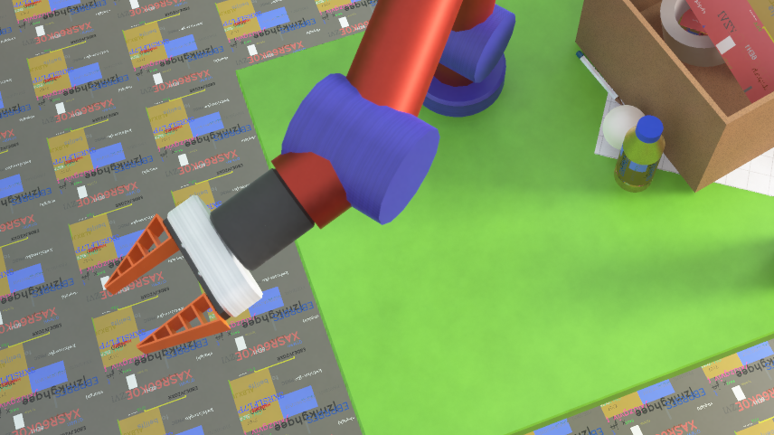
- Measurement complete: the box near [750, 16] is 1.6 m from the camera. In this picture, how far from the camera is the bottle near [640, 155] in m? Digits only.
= 1.59
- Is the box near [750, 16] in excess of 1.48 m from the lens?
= yes
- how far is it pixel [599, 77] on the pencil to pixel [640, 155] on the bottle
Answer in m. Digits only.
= 0.21
